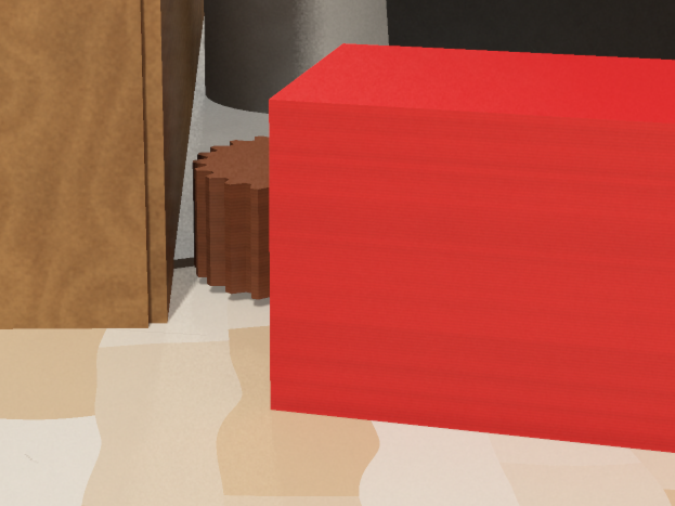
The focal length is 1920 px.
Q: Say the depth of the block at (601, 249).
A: Approx. 0.302 metres
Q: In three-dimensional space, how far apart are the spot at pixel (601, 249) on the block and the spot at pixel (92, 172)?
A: Approx. 0.102 metres
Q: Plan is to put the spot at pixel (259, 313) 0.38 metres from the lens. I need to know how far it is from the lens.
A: Approx. 0.372 metres
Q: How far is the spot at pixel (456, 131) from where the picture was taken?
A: Approx. 0.302 metres
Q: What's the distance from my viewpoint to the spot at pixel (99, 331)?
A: Approx. 0.362 metres
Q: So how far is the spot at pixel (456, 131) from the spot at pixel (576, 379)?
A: Approx. 0.044 metres
